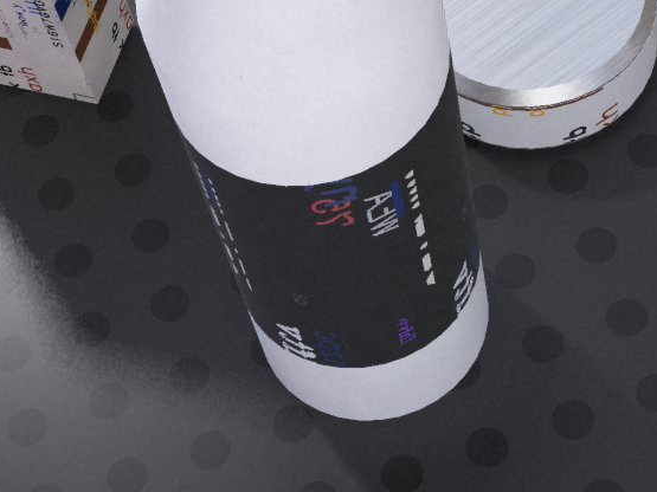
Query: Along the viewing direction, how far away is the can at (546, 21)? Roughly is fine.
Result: 26 in
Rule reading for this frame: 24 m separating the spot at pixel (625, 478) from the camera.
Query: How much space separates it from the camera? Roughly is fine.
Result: Roughly 24 in. The 24 m figure must have the wrong number or unit.
